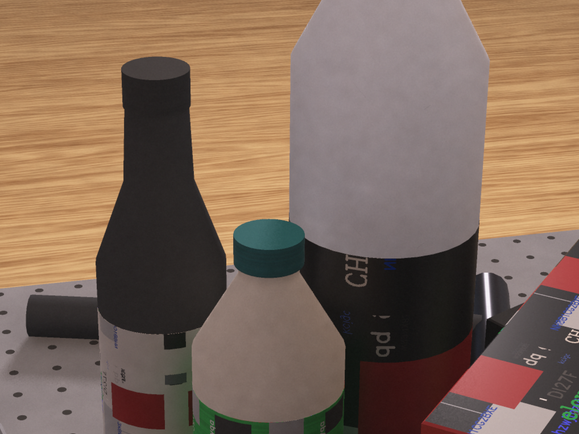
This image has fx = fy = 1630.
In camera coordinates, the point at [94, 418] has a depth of 34.7 in.
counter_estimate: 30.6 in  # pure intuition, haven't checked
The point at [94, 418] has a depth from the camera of 34.7 in.
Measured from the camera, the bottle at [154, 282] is 28.4 in away.
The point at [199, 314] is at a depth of 28.9 in.
